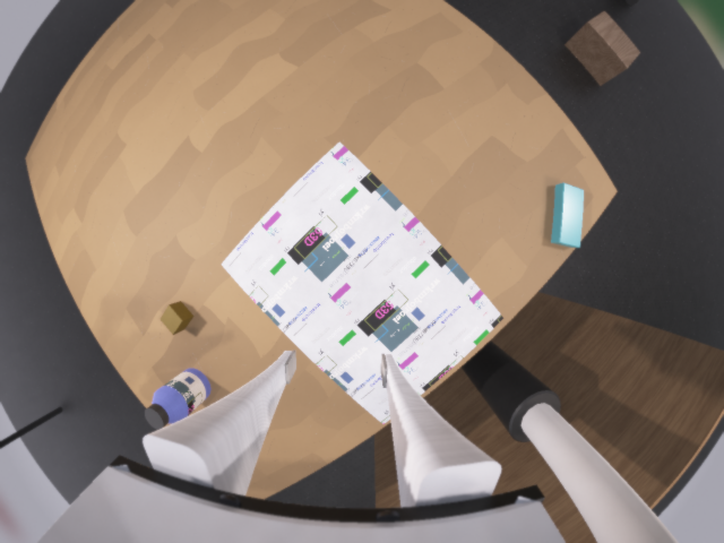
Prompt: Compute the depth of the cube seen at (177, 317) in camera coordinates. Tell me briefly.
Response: Roughly 31.8 cm.

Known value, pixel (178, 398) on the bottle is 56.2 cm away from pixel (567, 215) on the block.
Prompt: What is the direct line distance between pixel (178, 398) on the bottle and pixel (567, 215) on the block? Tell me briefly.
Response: I get 56.2 cm.

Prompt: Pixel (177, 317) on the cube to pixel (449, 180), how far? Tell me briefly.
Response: I get 39.8 cm.

